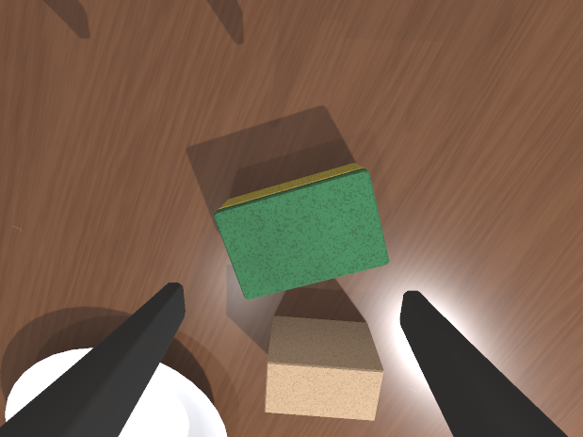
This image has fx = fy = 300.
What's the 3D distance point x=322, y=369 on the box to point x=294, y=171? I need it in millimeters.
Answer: 122 millimeters.
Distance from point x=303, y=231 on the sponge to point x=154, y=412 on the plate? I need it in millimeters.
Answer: 211 millimeters.
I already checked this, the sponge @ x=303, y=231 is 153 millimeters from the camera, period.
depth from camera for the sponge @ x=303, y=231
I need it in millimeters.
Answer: 153 millimeters.
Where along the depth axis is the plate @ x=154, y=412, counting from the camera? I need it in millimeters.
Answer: 227 millimeters.
